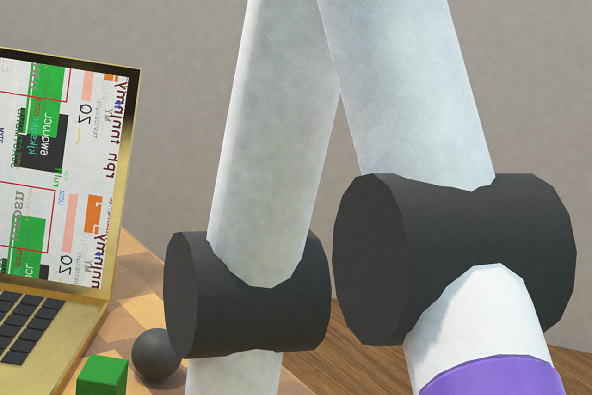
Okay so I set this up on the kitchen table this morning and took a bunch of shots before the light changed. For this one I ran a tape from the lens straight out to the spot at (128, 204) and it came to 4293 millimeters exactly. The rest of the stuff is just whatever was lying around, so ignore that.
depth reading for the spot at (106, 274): 1219 millimeters
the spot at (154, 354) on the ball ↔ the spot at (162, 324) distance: 149 millimeters
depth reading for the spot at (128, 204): 4293 millimeters
